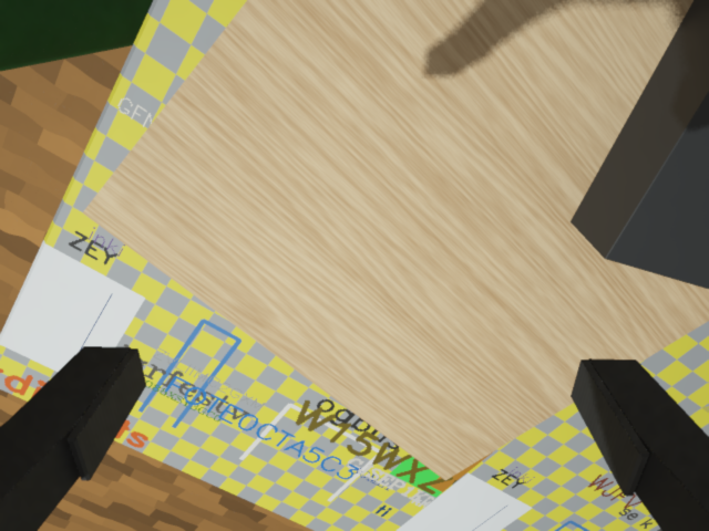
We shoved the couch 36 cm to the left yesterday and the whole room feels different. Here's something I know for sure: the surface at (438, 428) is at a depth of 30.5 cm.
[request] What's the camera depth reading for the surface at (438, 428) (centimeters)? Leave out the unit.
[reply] 30.5
